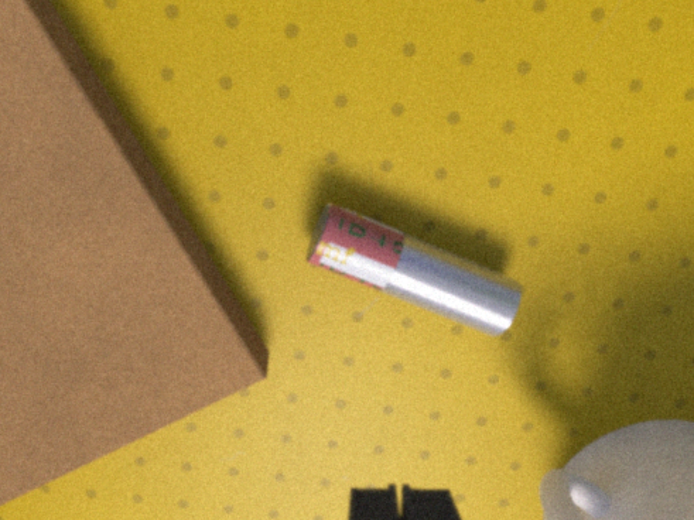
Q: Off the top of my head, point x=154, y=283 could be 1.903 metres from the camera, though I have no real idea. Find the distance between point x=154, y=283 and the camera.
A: ~0.203 metres
